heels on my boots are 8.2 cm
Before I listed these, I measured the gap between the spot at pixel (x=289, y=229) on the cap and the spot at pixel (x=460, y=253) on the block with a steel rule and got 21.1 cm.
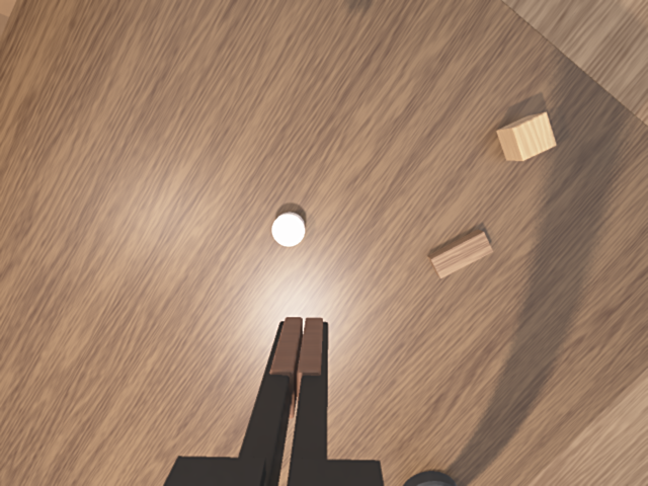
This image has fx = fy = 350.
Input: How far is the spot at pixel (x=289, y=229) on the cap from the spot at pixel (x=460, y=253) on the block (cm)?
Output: 21.1
